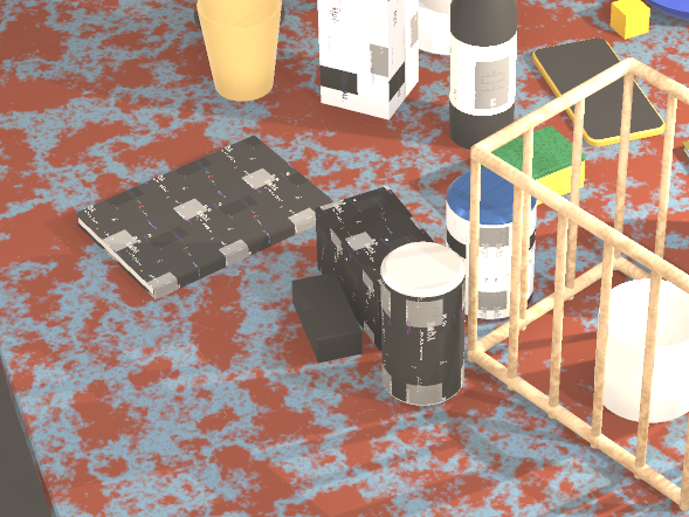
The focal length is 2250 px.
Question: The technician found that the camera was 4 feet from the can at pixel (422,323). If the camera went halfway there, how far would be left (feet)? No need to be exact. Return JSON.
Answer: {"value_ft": 2}

